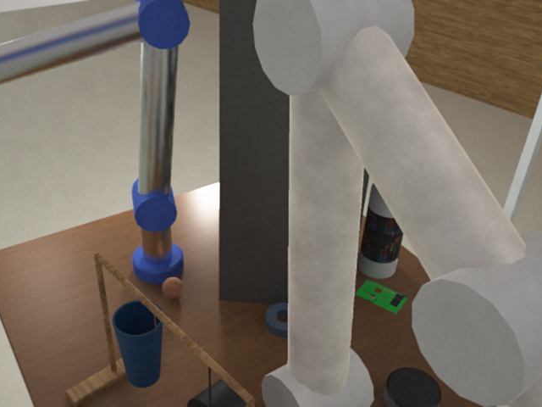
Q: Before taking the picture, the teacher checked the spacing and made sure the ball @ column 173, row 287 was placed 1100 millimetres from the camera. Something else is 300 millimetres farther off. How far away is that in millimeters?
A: 1400
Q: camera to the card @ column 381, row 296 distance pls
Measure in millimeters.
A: 1159
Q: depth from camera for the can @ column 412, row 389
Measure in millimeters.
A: 942
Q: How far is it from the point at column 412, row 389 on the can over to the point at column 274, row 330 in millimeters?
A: 249
